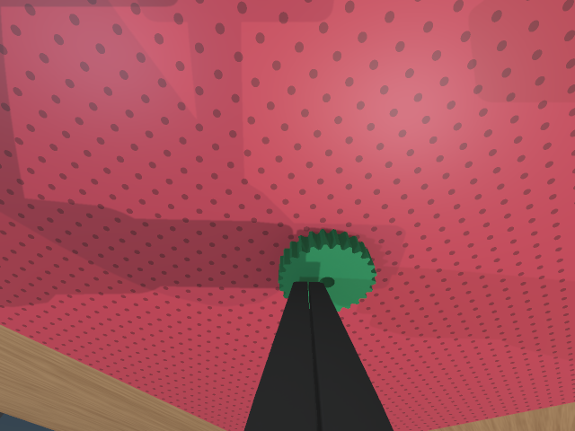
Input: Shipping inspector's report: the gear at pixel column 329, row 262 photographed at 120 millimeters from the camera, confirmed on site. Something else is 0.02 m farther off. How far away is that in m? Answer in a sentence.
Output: That comes to 0.14 m.
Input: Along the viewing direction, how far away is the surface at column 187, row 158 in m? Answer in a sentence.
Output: That's 0.105 m.
